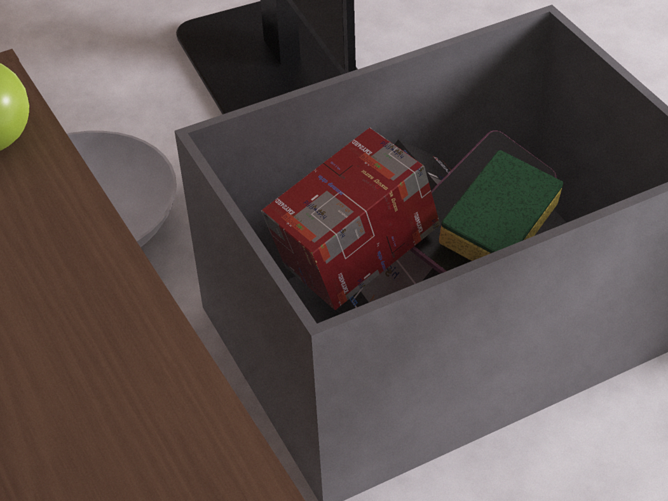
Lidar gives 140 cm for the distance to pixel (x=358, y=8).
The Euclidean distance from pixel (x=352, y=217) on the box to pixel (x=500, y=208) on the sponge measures 12.1 cm.
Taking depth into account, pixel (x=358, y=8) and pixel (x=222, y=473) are 89.1 cm apart.
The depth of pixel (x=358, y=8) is 140 cm.
